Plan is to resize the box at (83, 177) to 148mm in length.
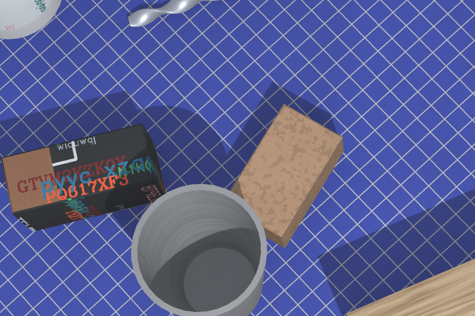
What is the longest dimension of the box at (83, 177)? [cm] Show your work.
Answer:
Distance from the camera ≈ 76.9 cm
Endpoints: (8, 196), (158, 160)
Size in the image = √((158 − 8)² + (196 − 160)²) = 154 px
Focal length ≈ 1420 px
True size = distance from the camera × size in the image / focal length = 76.9 × 154 / 1420 = 8.3 cm
